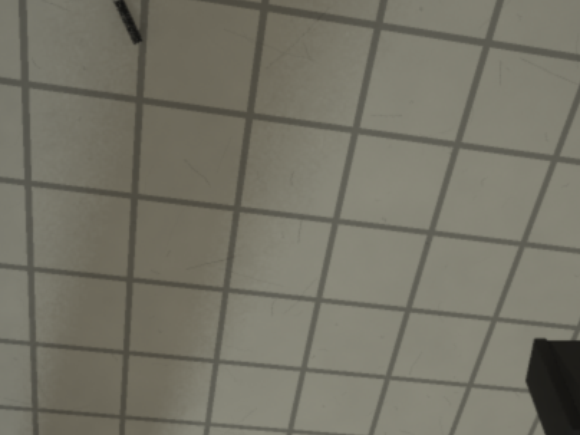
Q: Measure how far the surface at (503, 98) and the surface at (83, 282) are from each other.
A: 7.5 in
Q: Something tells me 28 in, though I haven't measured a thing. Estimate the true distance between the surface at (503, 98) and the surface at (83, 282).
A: 7.5 in
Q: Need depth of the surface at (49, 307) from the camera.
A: 12.3 in
